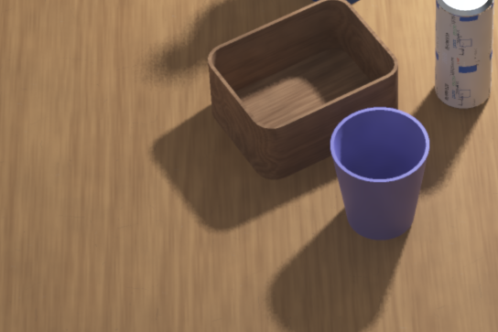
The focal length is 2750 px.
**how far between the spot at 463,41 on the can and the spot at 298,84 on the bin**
18 cm

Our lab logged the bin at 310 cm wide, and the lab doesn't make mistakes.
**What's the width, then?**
310 cm can't be right. It looks like about 17 cm.

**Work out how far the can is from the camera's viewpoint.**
251 cm

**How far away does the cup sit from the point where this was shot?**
250 cm

